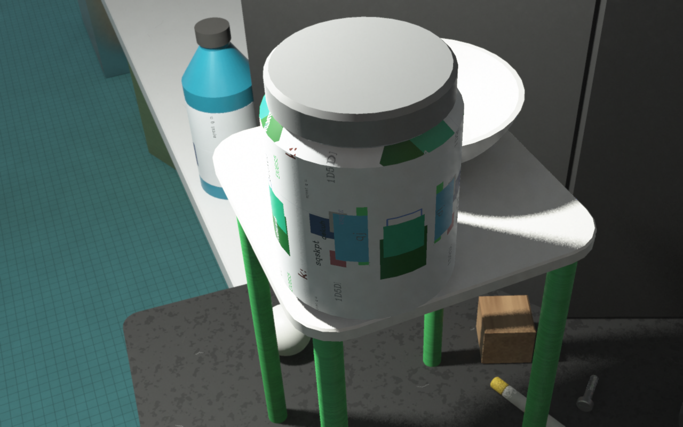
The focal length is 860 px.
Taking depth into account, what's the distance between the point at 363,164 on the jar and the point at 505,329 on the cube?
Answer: 35.4 cm
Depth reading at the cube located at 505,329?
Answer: 62.8 cm
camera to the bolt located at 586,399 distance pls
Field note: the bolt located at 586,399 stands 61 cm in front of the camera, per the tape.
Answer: 61 cm
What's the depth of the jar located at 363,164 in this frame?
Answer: 30.9 cm
